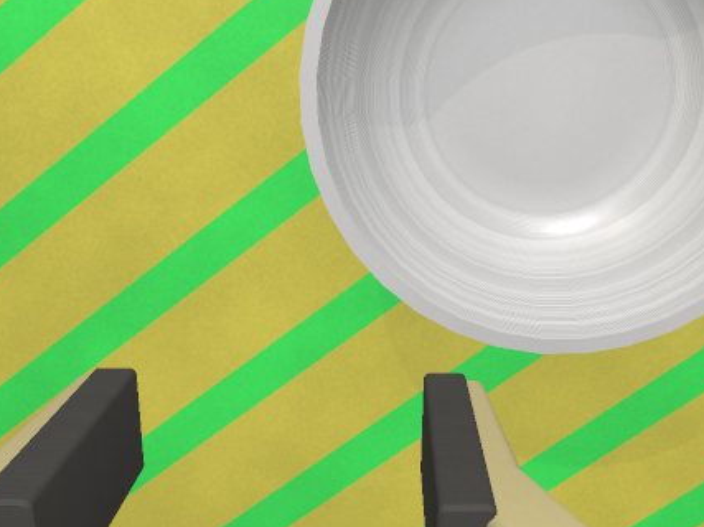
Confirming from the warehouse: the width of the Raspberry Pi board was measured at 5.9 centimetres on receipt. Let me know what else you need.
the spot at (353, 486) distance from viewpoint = 17 centimetres
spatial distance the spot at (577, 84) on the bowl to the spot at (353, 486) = 11 centimetres
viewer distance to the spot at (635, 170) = 14 centimetres
